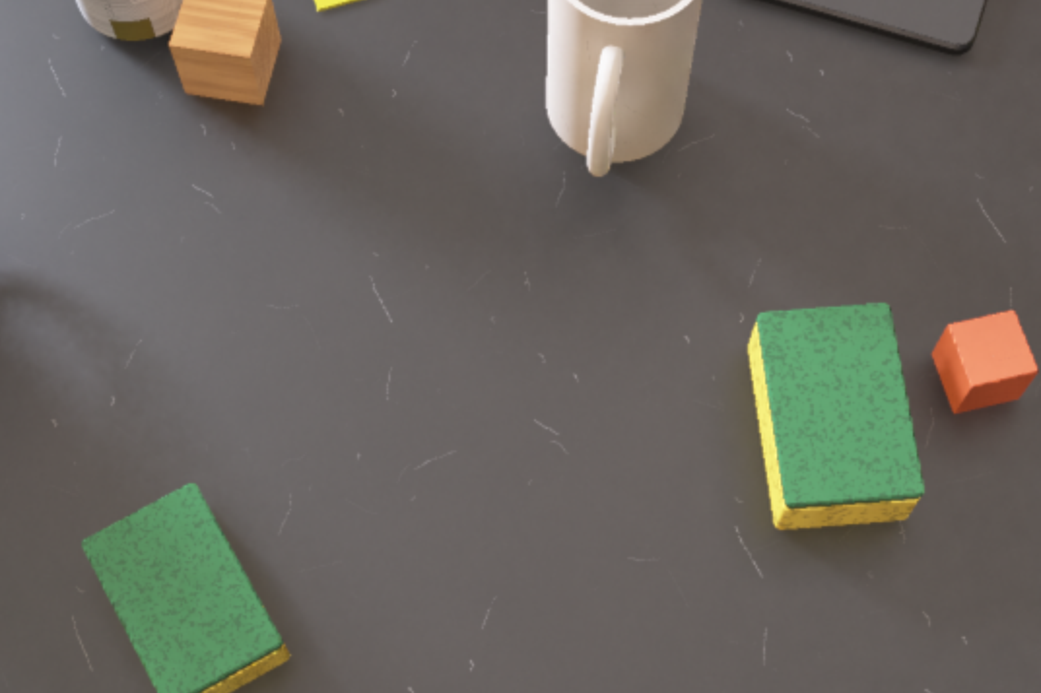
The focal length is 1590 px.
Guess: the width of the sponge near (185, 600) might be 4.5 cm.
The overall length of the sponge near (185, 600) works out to 8.9 cm.
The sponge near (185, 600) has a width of 5.5 cm.
